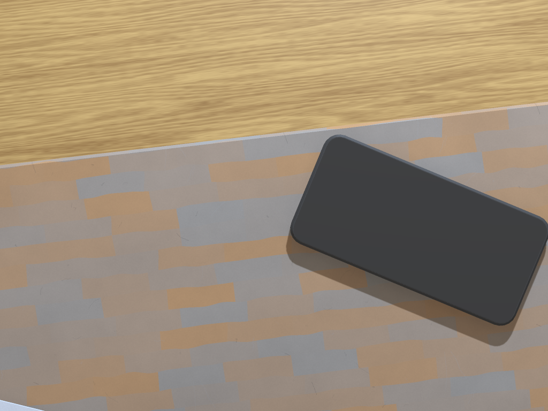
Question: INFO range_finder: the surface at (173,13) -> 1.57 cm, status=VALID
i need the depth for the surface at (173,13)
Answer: Roughly 1.57 m. The 1.57 cm figure must have the wrong number or unit.

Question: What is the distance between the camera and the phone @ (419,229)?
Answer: 0.754 m

